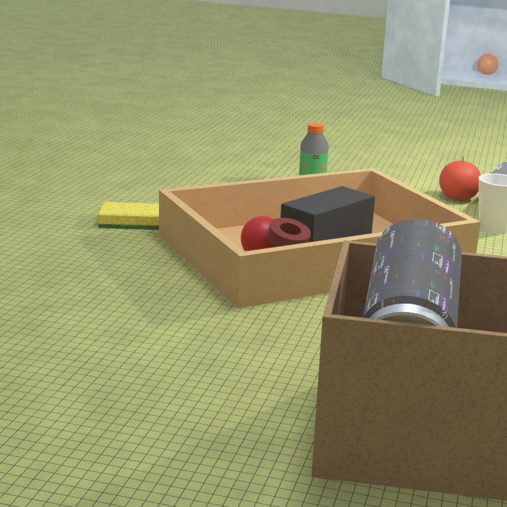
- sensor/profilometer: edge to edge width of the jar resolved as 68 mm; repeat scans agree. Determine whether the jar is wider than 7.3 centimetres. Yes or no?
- no
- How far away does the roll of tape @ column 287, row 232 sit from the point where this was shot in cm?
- 108.4 centimetres
